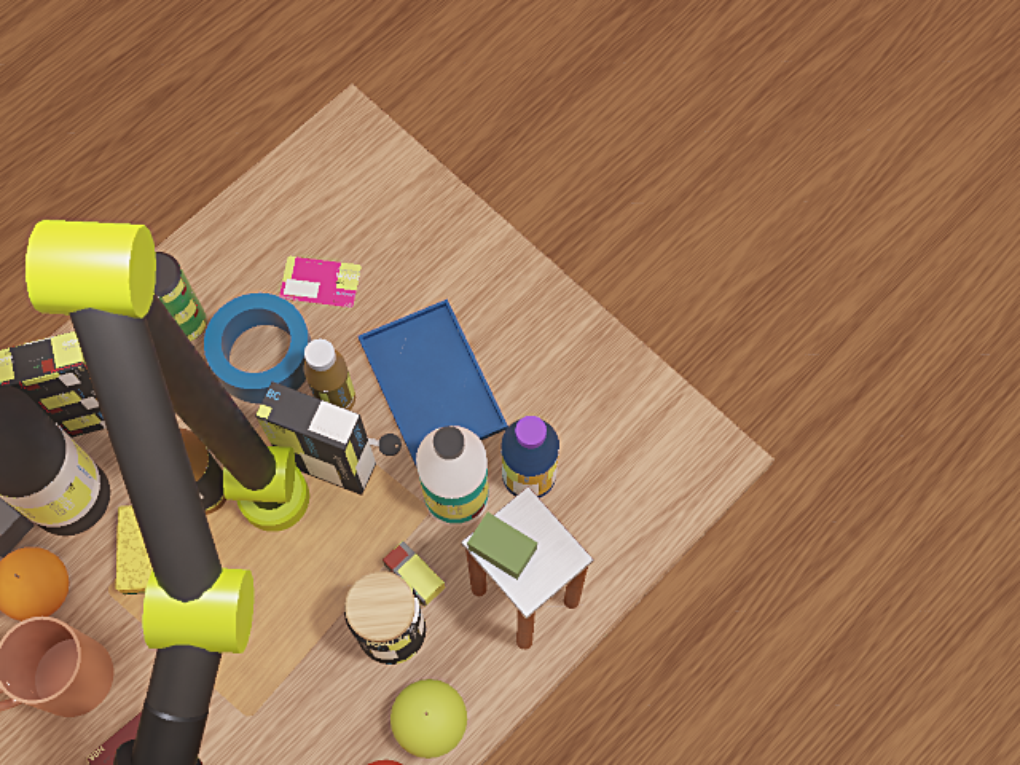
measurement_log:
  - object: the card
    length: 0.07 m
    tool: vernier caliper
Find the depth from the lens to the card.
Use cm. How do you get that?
Physical size = 7.0 cm, as given
Opposite edges: (283, 277), (356, 286)
Size in pixels = sqrt((356 - 283)^2 + (286 - 277)^2) = 74 px
Focal length: about 1350 px
Distance from the camera = focal length * physical size / size in pixels = 1350 * 7.0 / 74 = 127.7 cm
